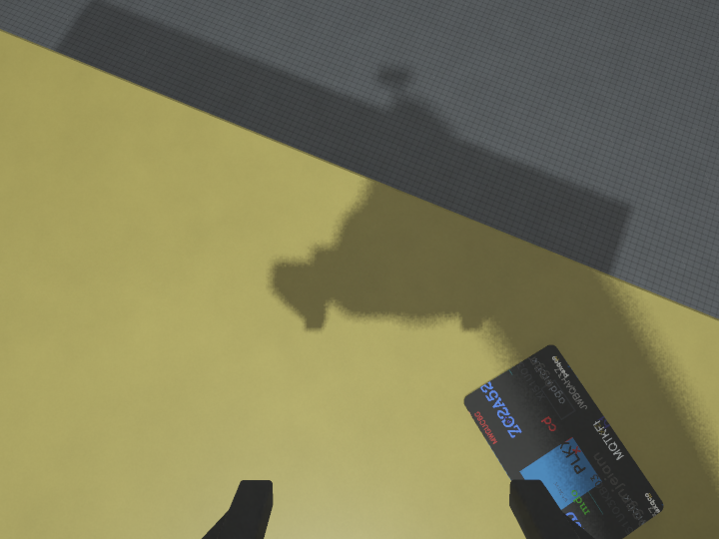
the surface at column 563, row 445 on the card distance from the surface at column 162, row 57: 1353 millimeters
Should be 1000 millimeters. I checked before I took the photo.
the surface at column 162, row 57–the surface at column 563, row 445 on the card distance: 1000 millimeters
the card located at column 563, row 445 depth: 167 millimeters
